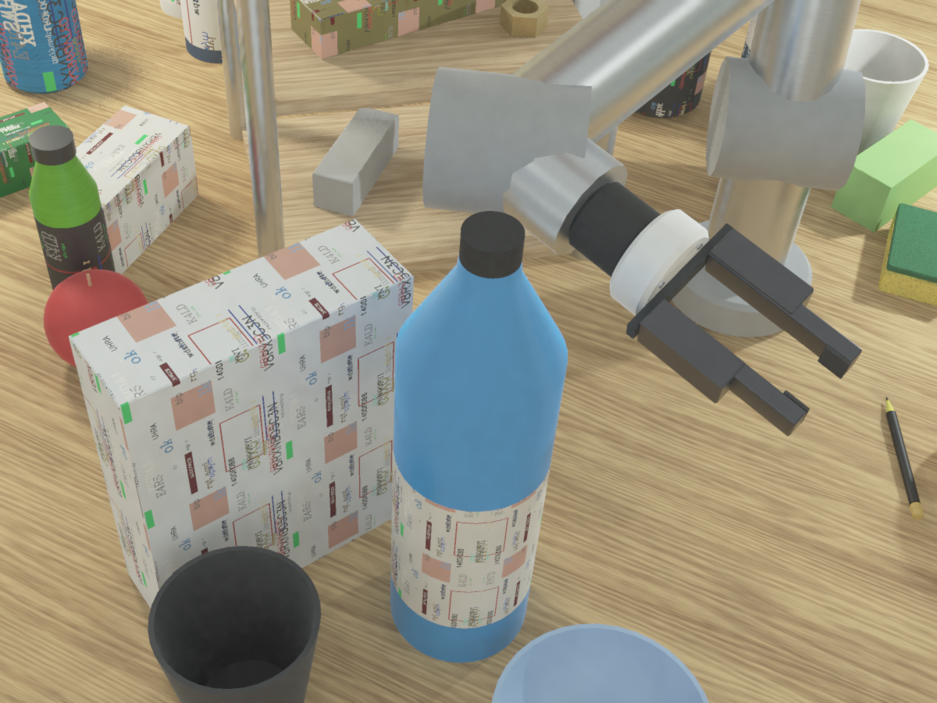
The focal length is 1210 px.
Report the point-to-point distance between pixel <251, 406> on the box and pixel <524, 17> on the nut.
41.5cm
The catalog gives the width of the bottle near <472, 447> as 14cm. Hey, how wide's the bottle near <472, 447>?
14cm
